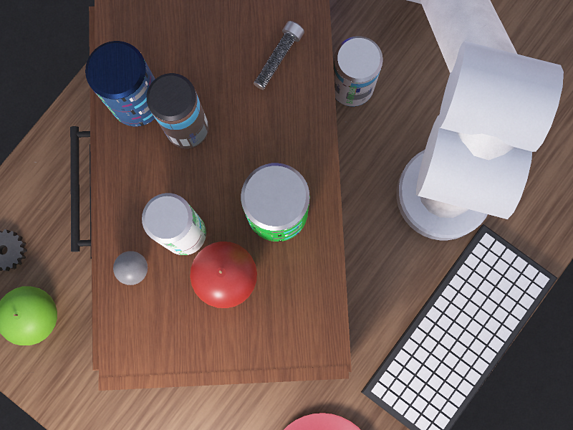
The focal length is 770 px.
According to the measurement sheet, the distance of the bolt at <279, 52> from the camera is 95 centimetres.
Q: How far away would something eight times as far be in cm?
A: 760
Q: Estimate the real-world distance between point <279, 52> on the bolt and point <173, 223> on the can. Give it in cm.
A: 27.8
